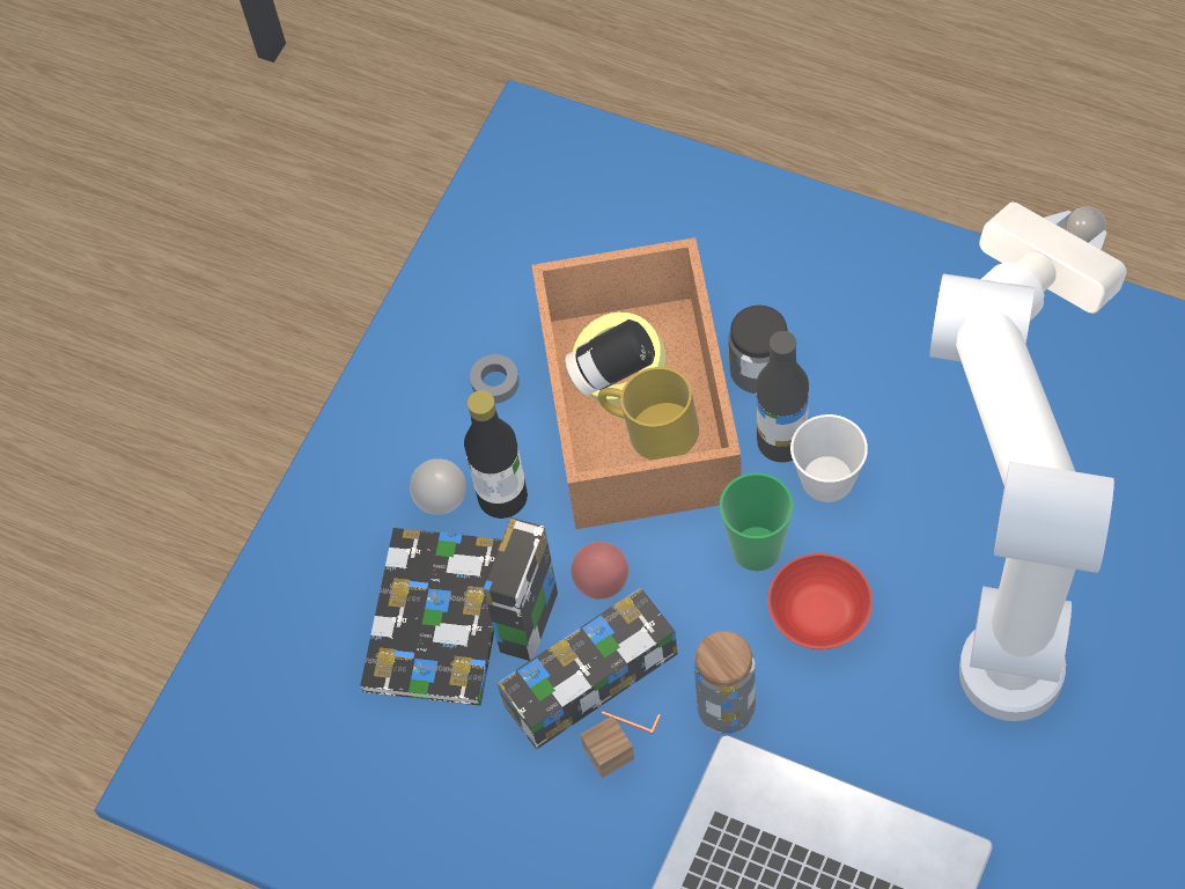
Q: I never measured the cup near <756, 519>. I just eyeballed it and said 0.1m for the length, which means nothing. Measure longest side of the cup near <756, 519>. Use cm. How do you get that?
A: Distance ≈ 260.3 cm
Edges: (756, 472), (756, 570)
Apparent span = 570 - 472 = 98 px
Focal length ≈ 2270 px
Real span = distance · apparent span / focal length = 260.3 · 98 / 2270 = 11.2 cm
